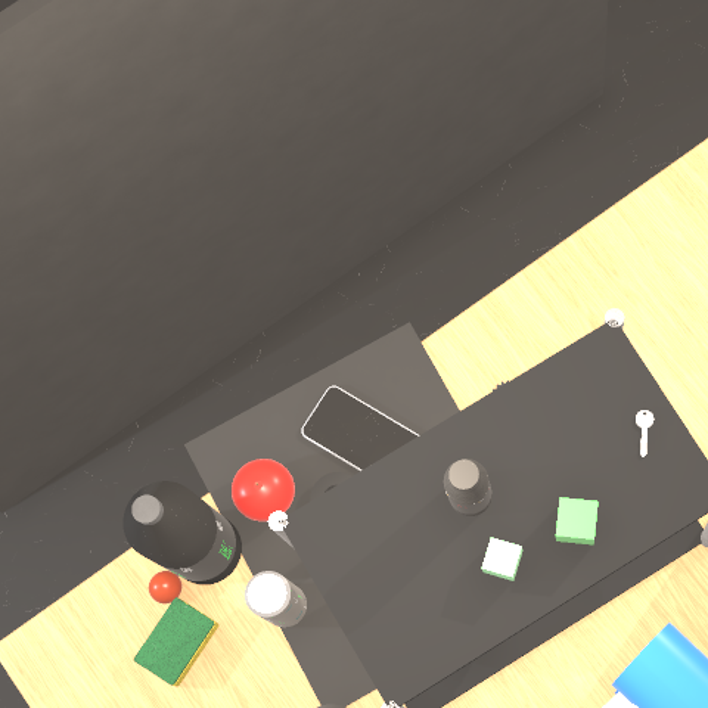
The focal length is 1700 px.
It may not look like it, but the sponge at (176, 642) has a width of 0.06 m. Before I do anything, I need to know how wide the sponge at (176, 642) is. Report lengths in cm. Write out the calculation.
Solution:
True size ≈ 6.0 cm, as given
So the width is 6.0 cm.
